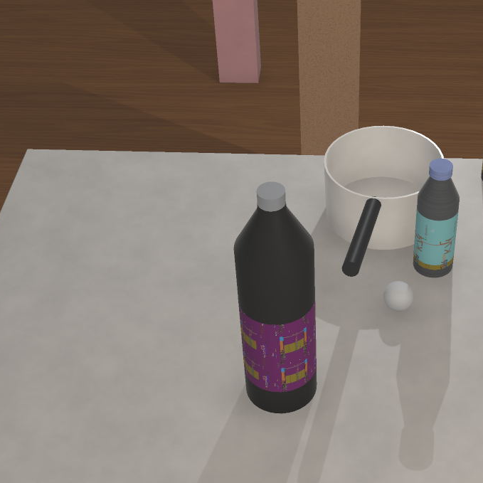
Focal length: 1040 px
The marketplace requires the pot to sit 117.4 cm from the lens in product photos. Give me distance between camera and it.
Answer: 159.2 cm
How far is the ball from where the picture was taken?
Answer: 136.1 cm
